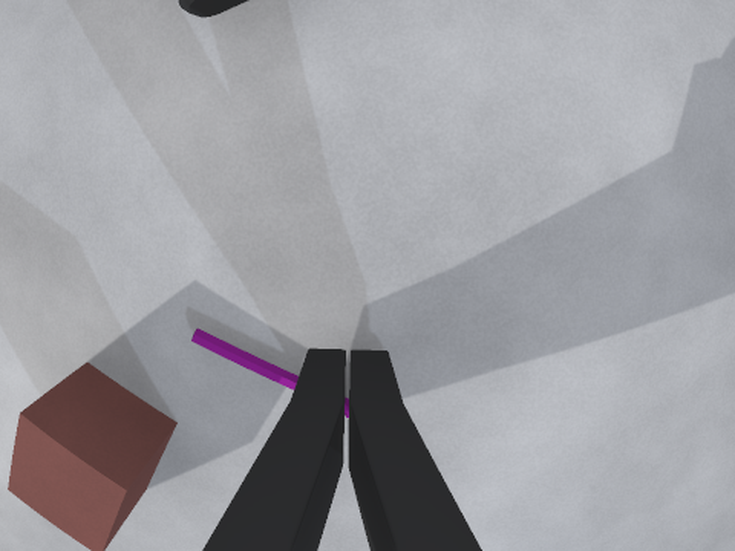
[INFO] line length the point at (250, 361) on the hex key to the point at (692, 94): 0.126 m
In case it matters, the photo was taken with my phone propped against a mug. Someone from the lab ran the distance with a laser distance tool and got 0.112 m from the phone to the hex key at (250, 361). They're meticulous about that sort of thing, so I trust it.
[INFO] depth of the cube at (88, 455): 0.093 m
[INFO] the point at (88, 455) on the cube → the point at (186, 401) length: 0.032 m
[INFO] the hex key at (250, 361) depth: 0.112 m
